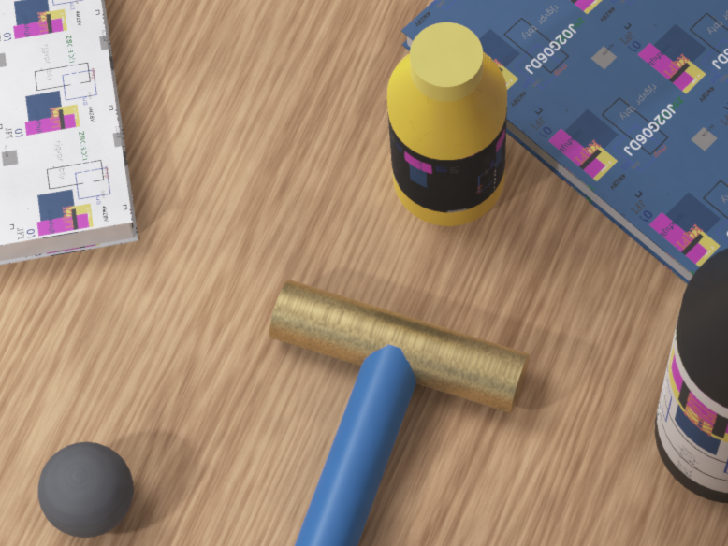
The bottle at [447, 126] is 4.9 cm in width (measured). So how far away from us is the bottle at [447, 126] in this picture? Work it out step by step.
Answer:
True size = 4.9 cm (from the question)
Edge pixels: (388, 124), (505, 124)
Apparent size = 505 - 388 = 117 px
Focal length: about 2260 px
Depth = focal length * true size / apparent size = 2260 * 4.9 / 117 = 94.6 cm
